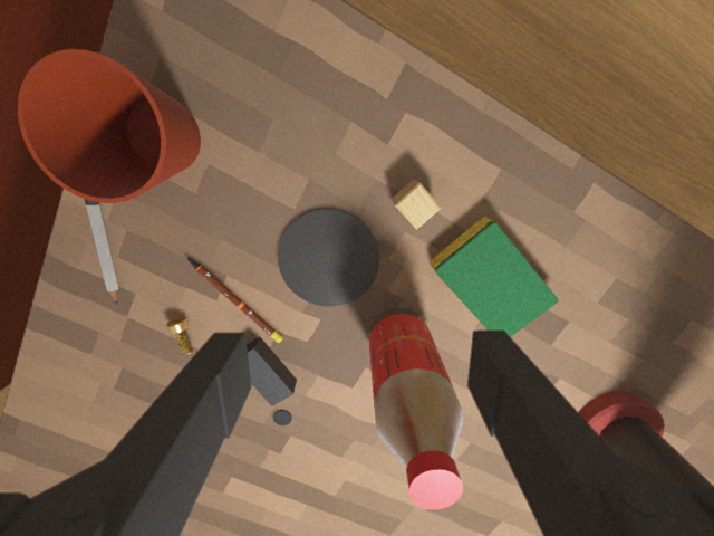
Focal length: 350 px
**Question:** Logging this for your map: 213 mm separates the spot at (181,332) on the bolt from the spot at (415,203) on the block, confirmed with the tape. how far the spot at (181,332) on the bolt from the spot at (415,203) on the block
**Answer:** 213 mm

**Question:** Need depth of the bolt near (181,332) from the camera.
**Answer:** 288 mm

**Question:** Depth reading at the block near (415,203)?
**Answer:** 238 mm

